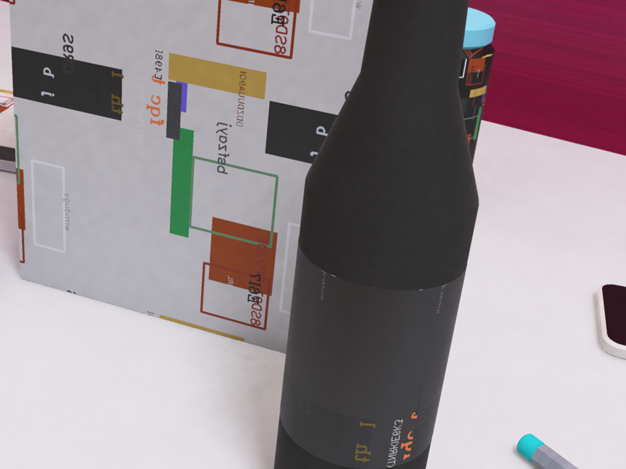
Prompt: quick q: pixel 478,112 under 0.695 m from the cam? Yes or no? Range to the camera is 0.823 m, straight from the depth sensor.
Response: no

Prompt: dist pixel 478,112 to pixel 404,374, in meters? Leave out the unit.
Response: 0.452

